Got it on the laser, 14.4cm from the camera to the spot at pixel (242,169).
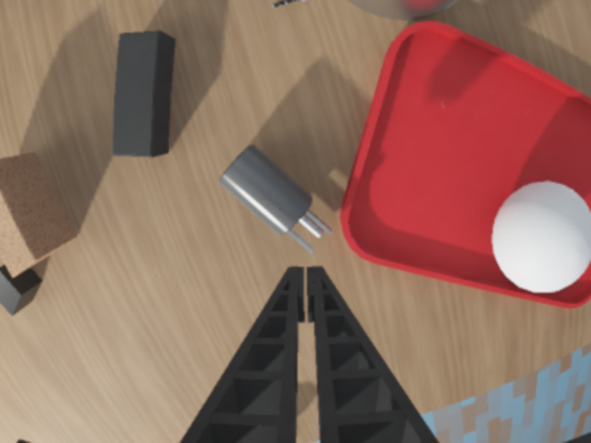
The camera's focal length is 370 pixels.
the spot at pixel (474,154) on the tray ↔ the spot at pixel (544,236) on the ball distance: 5.5cm
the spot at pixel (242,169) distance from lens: 14.4cm
